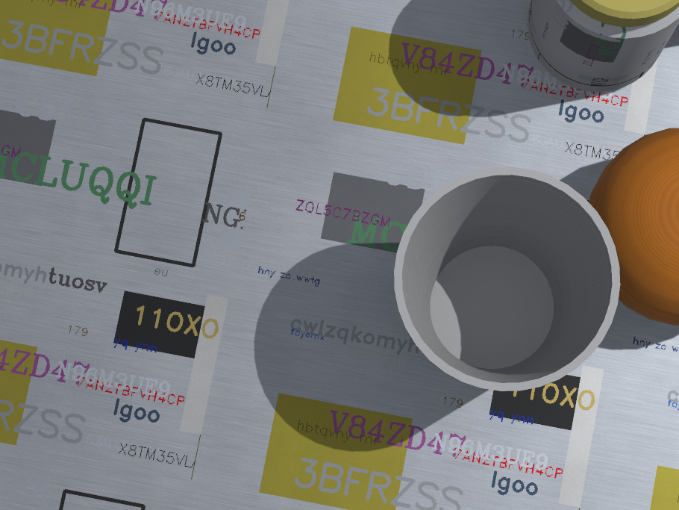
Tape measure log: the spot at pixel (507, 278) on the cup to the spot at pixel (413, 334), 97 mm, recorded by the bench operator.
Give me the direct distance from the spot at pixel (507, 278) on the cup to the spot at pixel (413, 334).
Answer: 97 mm.
